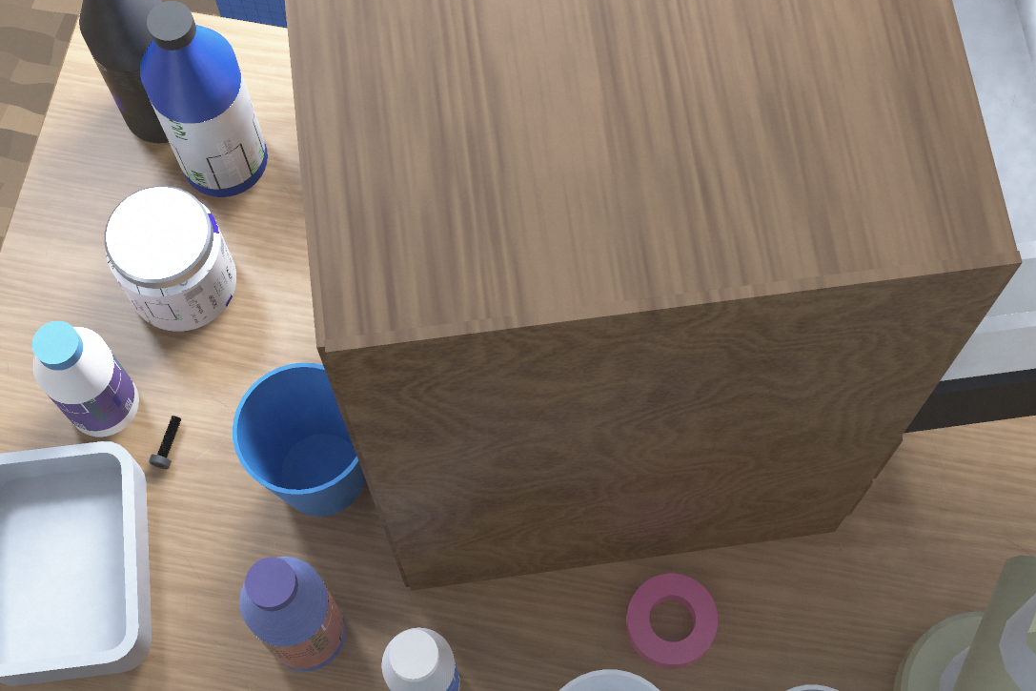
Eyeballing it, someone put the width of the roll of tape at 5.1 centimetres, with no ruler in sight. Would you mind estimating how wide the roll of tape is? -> 6.2 centimetres
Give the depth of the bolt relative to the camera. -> 121.1 centimetres
